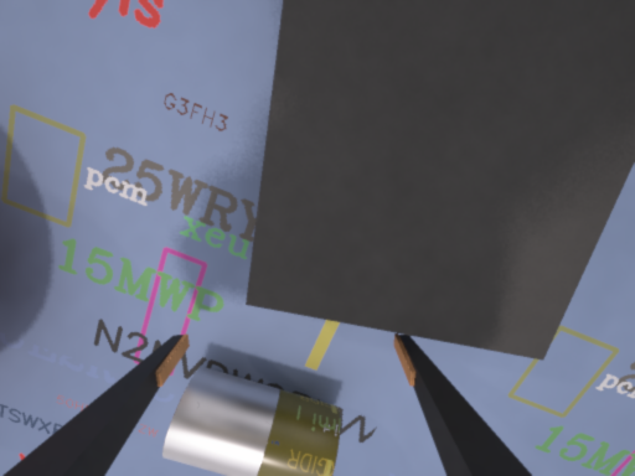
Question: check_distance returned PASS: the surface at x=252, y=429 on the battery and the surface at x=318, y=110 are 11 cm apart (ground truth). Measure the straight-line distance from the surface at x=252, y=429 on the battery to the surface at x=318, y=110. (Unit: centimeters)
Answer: 11 cm

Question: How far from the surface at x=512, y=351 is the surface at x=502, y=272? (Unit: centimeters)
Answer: 2.7 cm

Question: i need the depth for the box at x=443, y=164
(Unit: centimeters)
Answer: 8.2 cm

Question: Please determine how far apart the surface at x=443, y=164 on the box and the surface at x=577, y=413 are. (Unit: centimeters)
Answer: 13.6 cm

